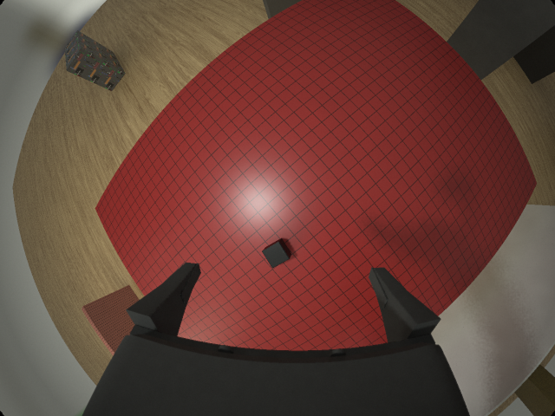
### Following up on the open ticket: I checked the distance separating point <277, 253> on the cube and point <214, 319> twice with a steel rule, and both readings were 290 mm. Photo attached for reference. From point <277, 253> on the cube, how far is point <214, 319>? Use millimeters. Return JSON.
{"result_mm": 290}

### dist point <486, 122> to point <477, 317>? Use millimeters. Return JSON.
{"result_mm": 571}

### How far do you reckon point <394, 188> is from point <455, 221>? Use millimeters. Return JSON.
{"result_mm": 204}

